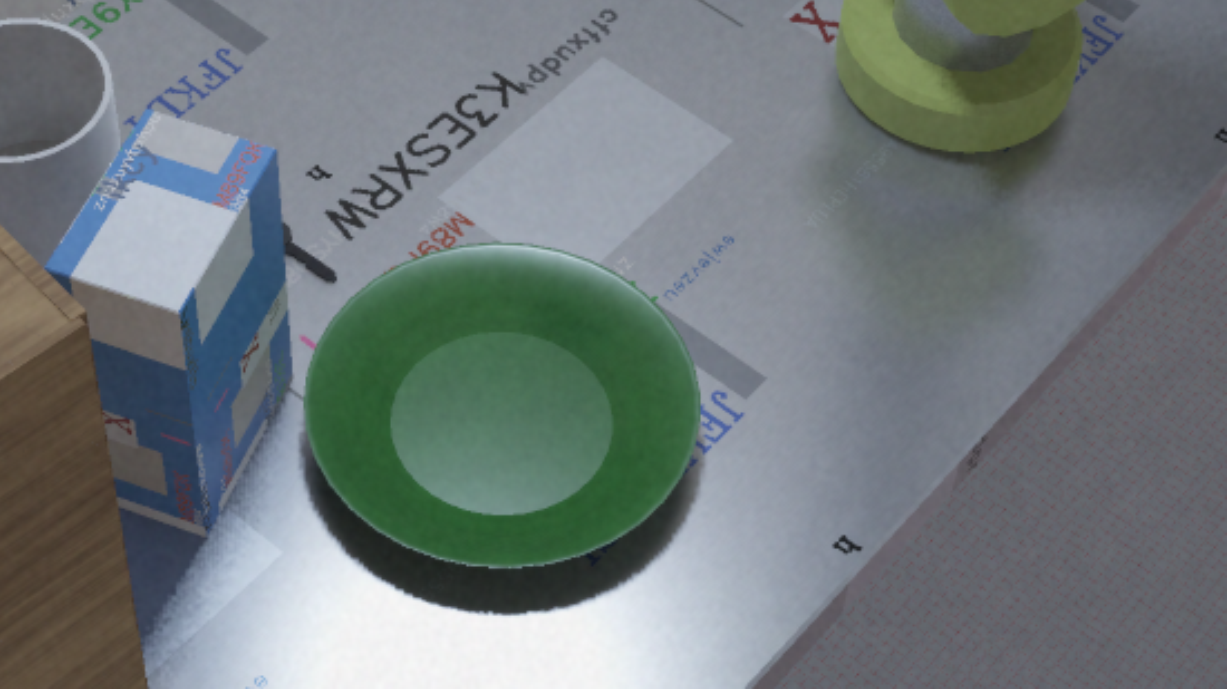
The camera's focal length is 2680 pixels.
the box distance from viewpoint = 41.1 inches.
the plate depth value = 47.5 inches.
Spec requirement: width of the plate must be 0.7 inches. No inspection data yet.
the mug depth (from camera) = 50.7 inches.
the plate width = 6.9 inches.
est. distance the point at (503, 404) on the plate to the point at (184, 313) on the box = 8.3 inches.
